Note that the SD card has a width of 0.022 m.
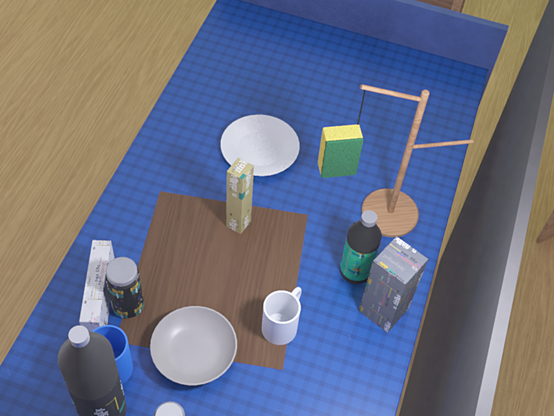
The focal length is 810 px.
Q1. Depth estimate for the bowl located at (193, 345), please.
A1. 1.58 m.

